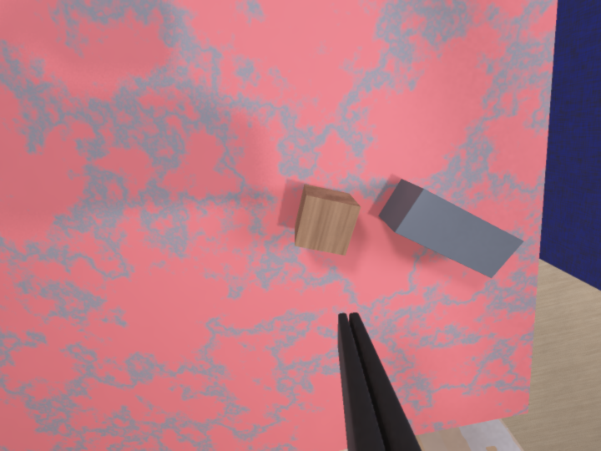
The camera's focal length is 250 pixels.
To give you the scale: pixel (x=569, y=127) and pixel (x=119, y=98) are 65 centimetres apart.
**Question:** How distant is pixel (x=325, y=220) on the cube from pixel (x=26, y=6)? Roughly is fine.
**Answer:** around 24 centimetres

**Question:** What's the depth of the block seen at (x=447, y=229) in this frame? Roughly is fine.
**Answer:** around 18 centimetres

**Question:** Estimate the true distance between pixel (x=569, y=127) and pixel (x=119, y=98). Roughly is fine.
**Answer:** 65 centimetres

